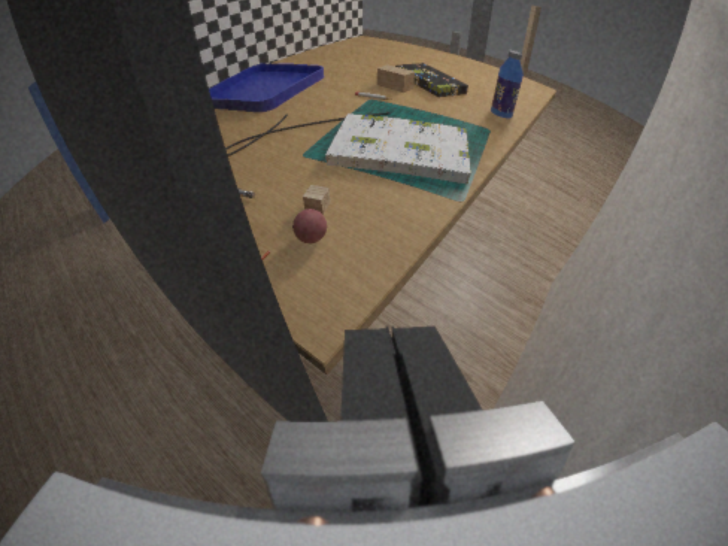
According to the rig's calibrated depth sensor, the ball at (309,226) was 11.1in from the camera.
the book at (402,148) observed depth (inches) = 15
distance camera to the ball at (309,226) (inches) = 11.1
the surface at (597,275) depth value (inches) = 20.8
